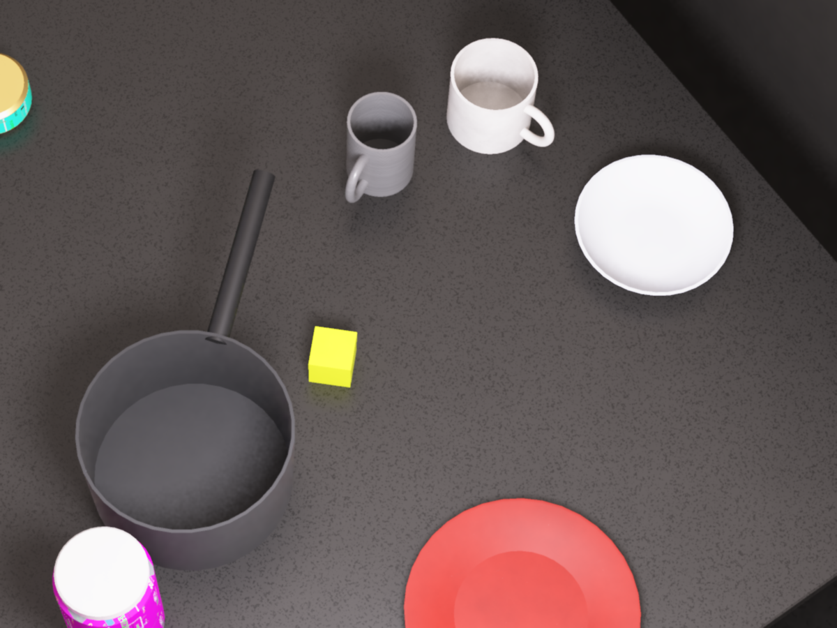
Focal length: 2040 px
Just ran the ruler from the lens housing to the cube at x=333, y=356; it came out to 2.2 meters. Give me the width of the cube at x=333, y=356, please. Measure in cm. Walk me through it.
Distance = 220.0 cm (given)
Endpoints: (310, 353), (354, 360)
Span in pixels = √((354 − 310)² + (360 − 353)²) = 45 px
True span = distance × span in pixels ÷ focal length = 220.0 × 45 ÷ 2040 = 4.9 cm
